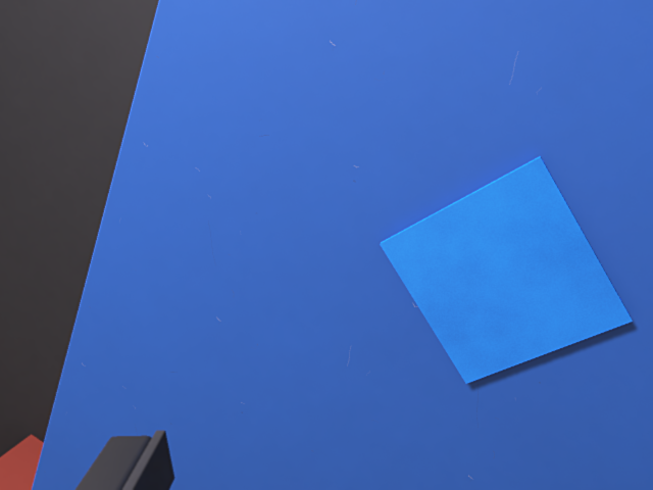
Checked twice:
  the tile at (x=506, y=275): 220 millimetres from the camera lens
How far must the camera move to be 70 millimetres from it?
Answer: That comes to 150 millimetres.
